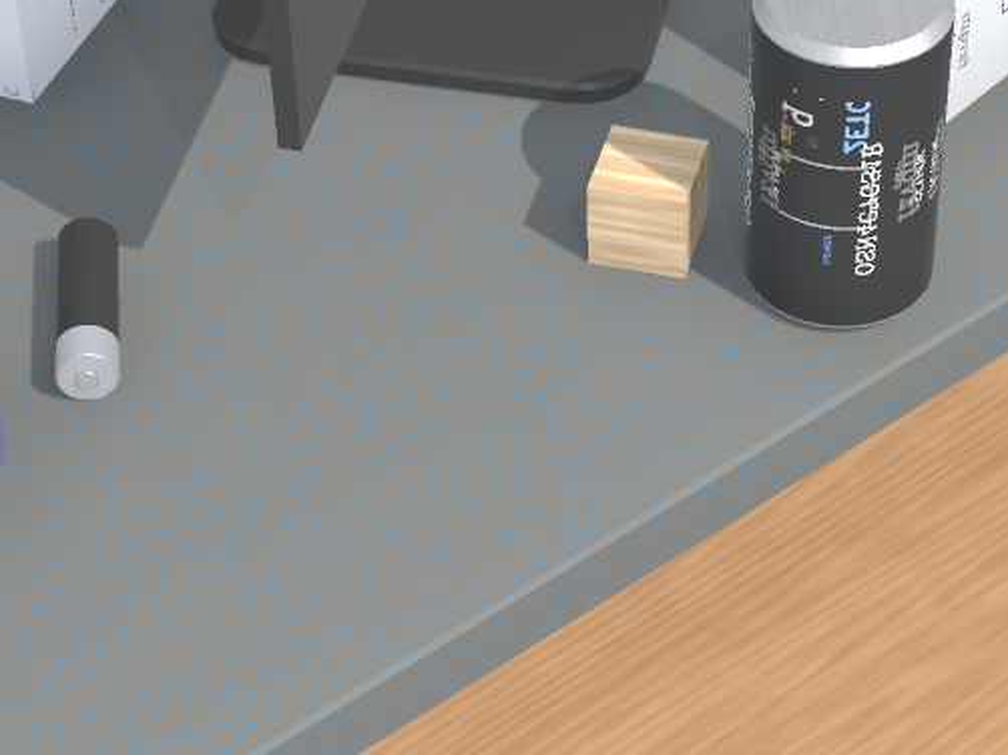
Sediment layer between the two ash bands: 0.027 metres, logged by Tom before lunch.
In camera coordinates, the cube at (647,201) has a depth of 1.069 metres.
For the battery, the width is 0.02 metres.
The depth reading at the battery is 1.045 metres.
